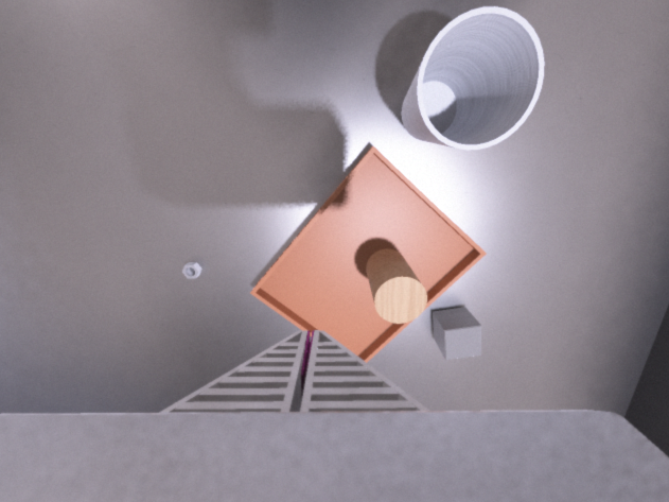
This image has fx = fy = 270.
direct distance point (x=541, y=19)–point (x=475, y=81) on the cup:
92 millimetres.
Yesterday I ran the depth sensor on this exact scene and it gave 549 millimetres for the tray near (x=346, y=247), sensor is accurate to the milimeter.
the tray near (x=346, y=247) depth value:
549 millimetres.
